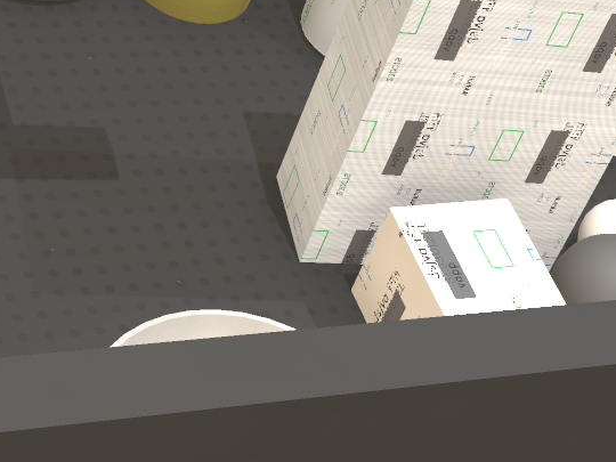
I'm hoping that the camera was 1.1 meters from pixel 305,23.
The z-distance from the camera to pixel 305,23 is 1.293 meters.
